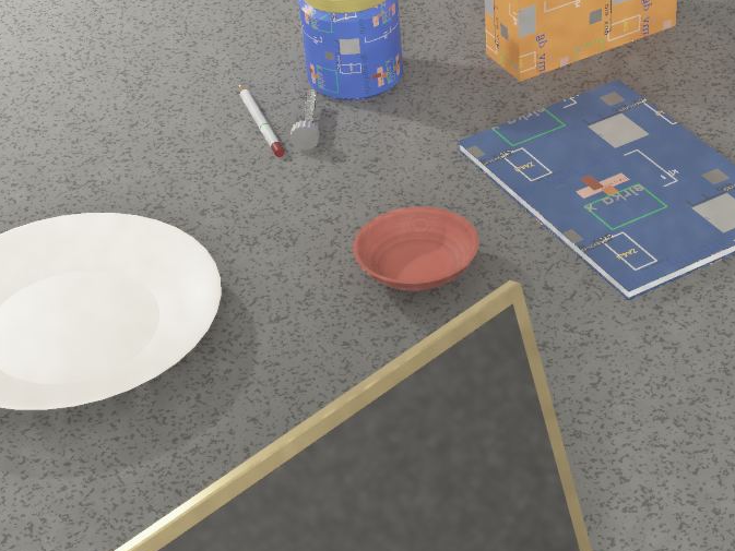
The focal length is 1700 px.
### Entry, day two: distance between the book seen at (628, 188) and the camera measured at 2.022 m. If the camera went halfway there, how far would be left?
It works out to 1.011 m.

